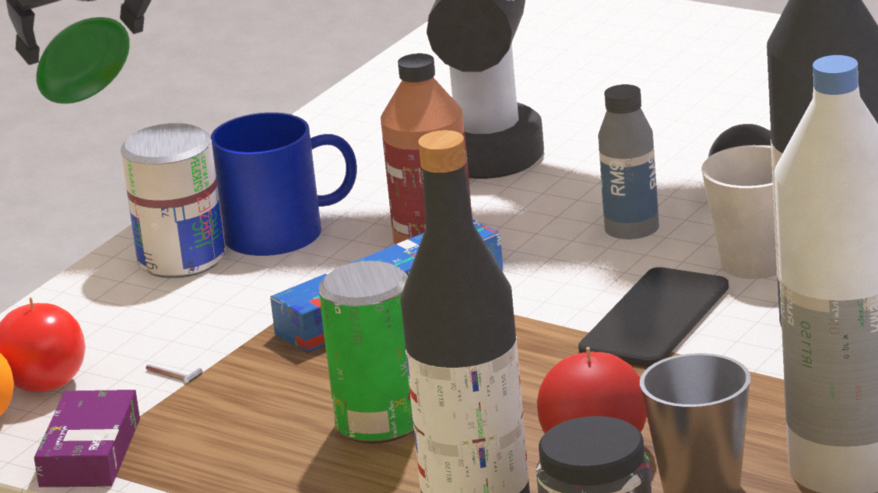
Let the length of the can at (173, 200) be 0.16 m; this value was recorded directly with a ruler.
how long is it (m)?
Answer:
0.16 m end to end.
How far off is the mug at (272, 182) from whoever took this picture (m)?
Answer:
That's 3.38 m.
